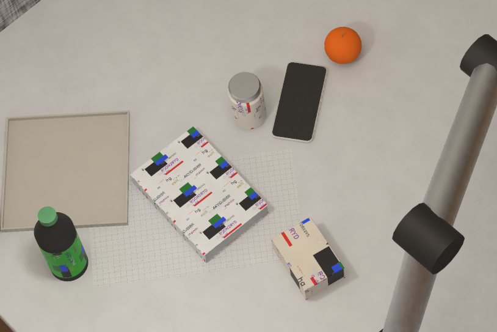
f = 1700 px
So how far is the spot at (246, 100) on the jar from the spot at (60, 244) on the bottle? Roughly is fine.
0.4 m.
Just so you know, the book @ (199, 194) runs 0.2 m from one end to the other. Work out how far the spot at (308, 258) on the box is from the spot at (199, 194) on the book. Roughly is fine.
0.2 m.
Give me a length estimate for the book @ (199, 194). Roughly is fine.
0.2 m.
